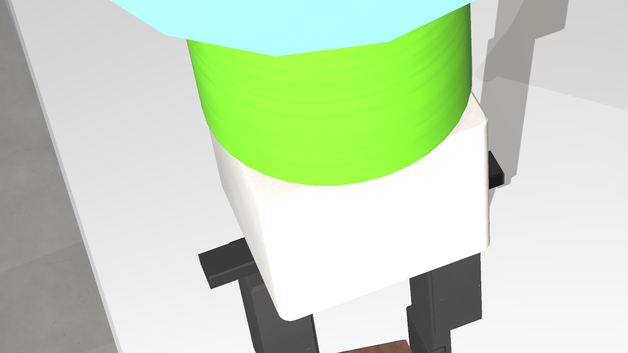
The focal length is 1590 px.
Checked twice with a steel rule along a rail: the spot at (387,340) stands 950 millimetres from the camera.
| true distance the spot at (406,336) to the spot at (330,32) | 540 millimetres |
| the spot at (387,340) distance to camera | 950 millimetres |
